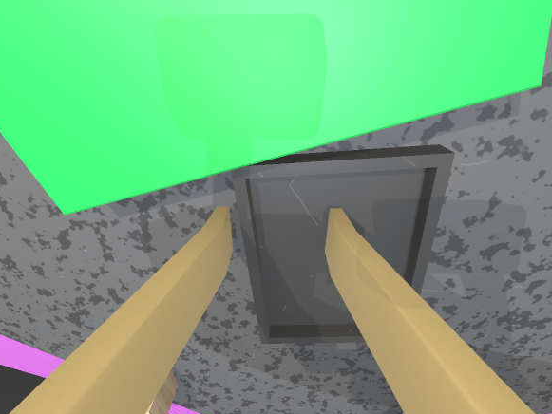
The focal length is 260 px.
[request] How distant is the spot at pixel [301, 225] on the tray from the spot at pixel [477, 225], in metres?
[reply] approx 0.082 metres
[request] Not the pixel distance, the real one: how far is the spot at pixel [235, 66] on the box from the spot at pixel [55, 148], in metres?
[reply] I'd say 0.069 metres.
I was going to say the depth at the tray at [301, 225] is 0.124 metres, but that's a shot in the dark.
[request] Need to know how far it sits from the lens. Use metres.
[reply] Looks like 0.122 metres.
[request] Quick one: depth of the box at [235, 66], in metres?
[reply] It's 0.076 metres away.
